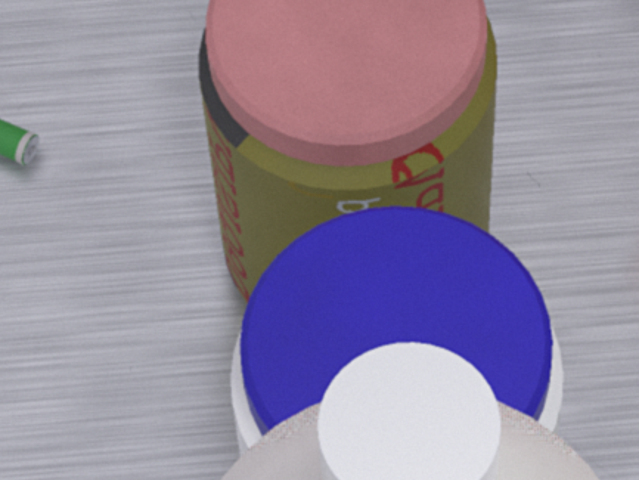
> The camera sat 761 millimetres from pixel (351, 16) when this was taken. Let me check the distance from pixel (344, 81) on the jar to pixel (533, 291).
107 millimetres
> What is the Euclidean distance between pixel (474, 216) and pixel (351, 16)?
93 millimetres
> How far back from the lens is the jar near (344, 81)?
750 millimetres
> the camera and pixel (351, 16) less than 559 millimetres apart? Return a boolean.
false
